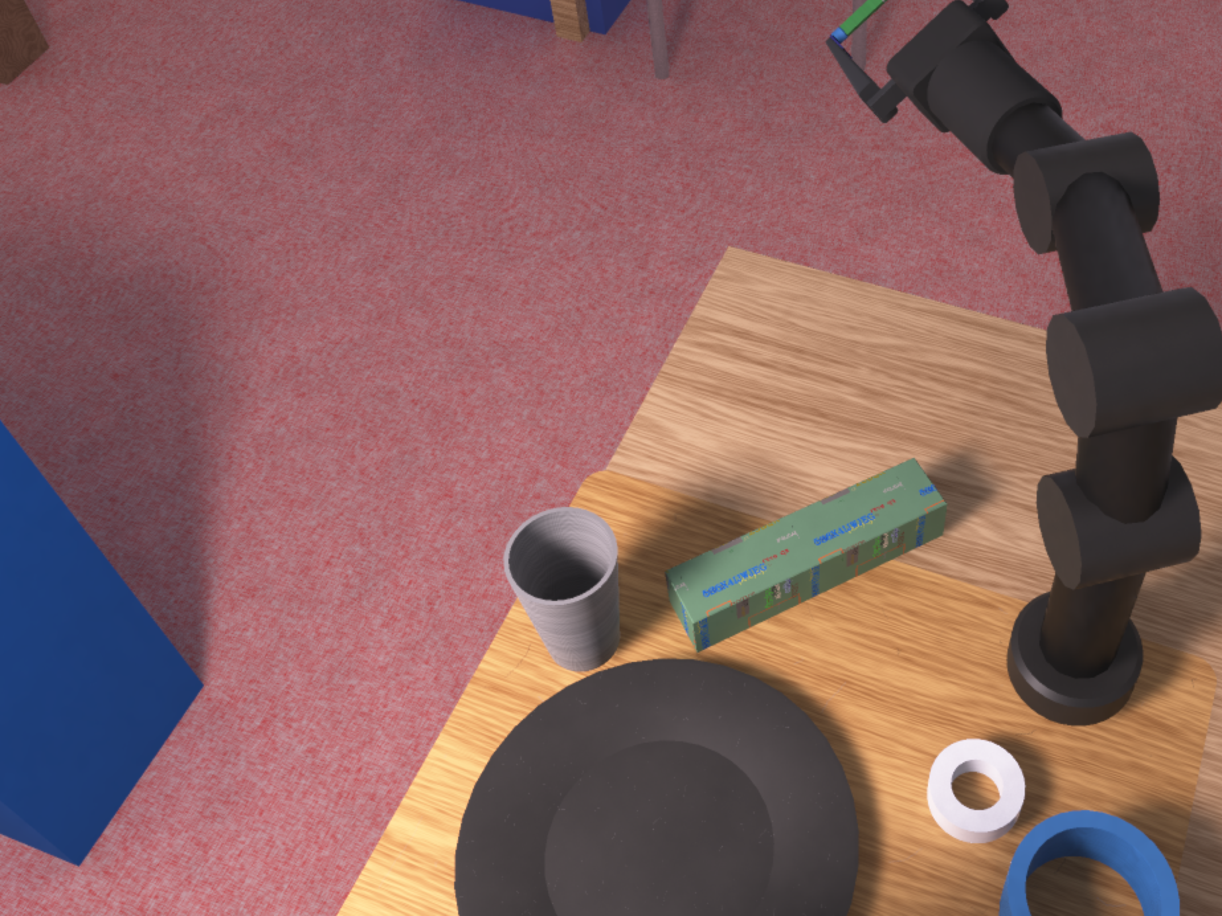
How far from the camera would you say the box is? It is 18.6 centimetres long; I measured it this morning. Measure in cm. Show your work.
Real size: about 18.6 cm (from the question)
Opposite edges: (677, 613), (936, 489)
Size in the image = sqrt((936 - 677)^2 + (613 - 489)^2) = 287 px
Focal length: about 1390 px
Depth = focal length * real size / size in the image = 1390 * 18.6 / 287 = 90.1 cm
